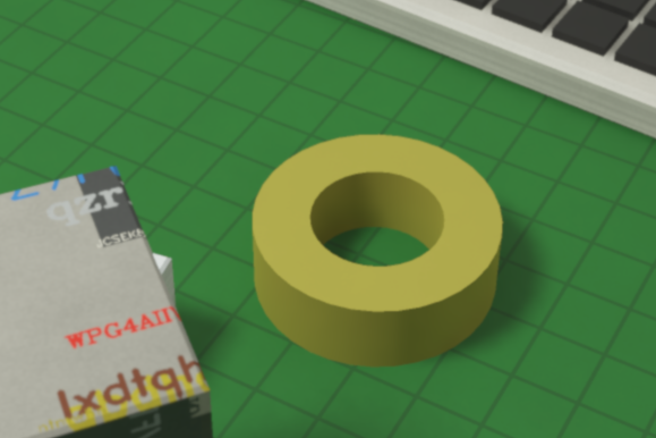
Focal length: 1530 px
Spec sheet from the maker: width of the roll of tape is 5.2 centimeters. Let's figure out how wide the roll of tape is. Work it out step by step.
Physical span = 5.2 cm (as stated)
Answer: 5.2 cm
